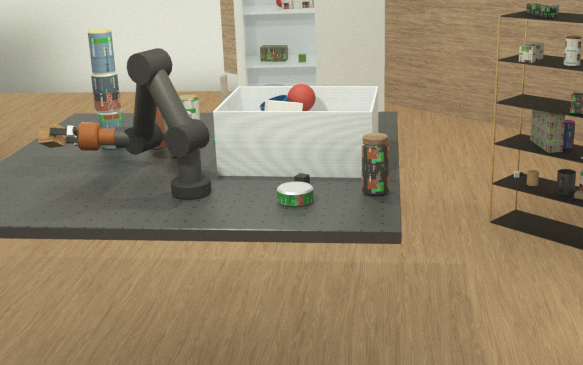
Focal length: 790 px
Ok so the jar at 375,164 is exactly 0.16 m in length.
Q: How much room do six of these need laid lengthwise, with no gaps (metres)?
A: That comes to 0.96 metres.
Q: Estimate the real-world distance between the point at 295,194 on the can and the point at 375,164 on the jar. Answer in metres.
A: I get 0.22 metres.
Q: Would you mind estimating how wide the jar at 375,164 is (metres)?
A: 0.07 metres wide.
